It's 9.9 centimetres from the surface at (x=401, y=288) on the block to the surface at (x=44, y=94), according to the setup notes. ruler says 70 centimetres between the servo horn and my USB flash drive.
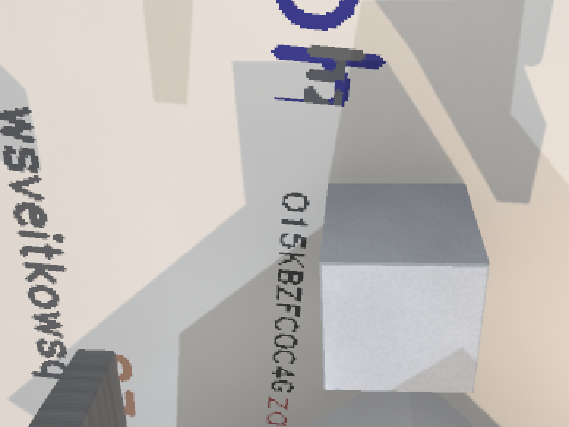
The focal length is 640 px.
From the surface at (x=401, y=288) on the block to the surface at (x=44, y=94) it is 9.9 centimetres.
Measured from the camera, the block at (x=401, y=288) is 13.4 centimetres away.
